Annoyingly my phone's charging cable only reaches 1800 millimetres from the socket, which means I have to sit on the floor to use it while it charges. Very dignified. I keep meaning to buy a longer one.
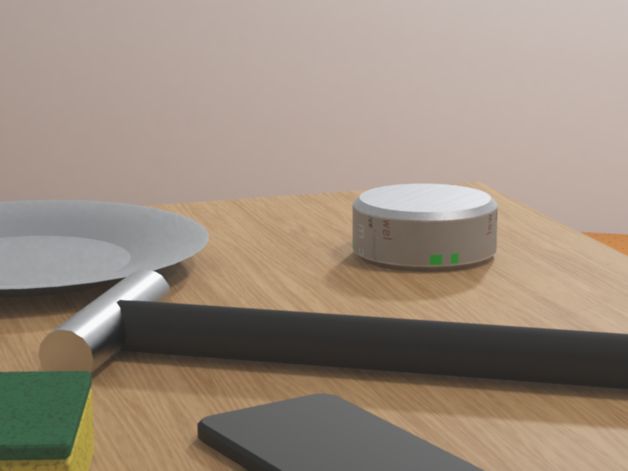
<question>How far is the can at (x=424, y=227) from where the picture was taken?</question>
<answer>988 millimetres from the camera.</answer>
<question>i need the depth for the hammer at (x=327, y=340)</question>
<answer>It's roughly 814 millimetres from the lens.</answer>
